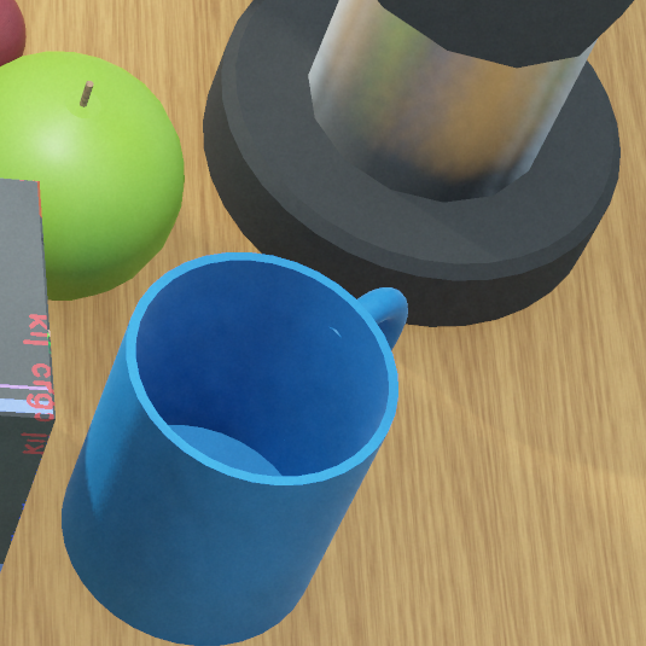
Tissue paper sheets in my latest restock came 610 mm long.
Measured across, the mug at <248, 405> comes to 81 mm.
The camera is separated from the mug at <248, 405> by 1016 mm.
